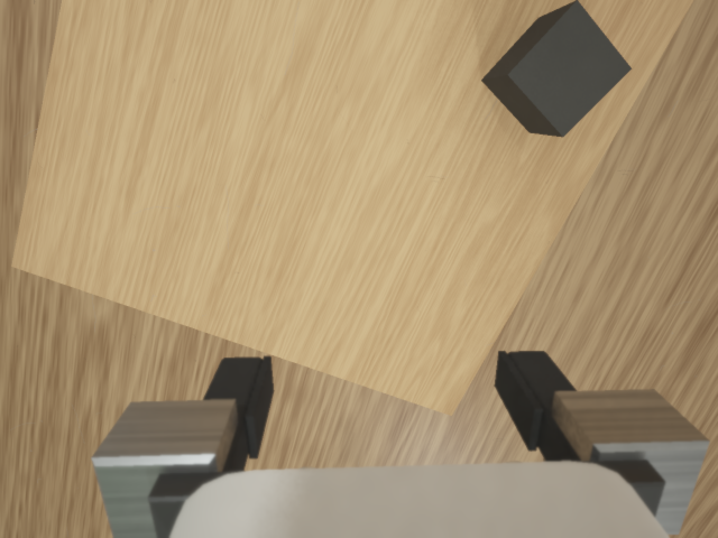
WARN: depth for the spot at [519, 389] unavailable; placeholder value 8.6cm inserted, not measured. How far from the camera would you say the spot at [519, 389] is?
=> approx. 10.7cm
